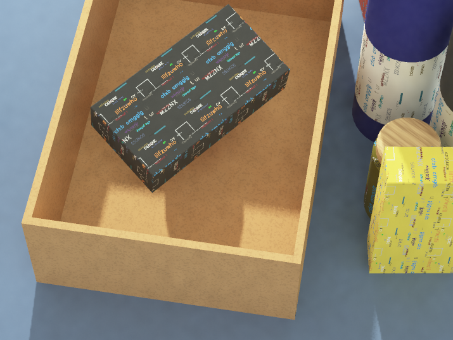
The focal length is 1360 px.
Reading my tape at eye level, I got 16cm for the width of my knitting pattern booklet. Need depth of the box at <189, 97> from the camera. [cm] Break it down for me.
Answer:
True size: about 10.1 cm
Endpoints: (158, 56), (222, 137)
Size in pixels = sqrt((222 - 158)^2 + (137 - 56)^2) = 103 px
Distance from the camera = focal length * true size / size in pixels = 1360 * 10.1 / 103 = 133.4 cm
